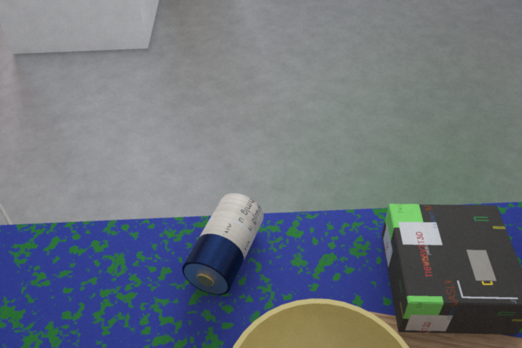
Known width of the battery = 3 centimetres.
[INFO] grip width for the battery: 3 centimetres
